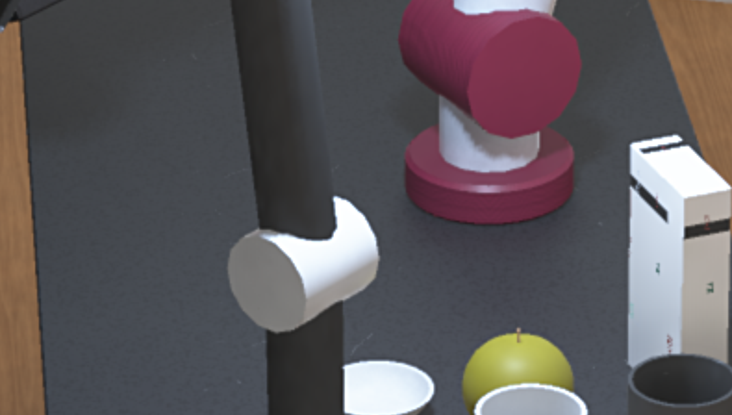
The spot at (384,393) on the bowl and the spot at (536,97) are 0.3 m apart.
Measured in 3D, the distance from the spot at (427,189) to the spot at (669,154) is 0.4 m.
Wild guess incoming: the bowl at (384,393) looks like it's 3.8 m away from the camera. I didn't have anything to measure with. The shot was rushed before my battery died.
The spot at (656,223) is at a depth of 3.5 m.
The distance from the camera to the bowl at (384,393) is 3.5 m.
